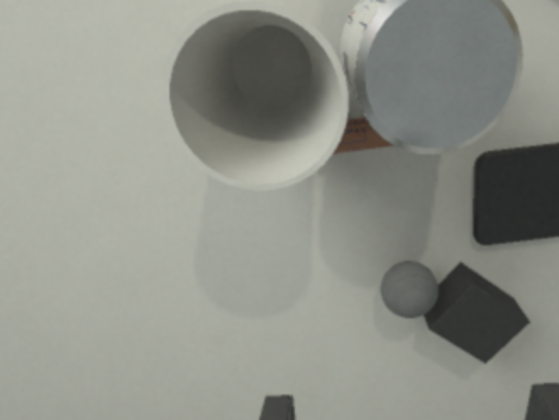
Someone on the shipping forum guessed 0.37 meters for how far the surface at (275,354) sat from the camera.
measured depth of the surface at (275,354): 0.41 meters.
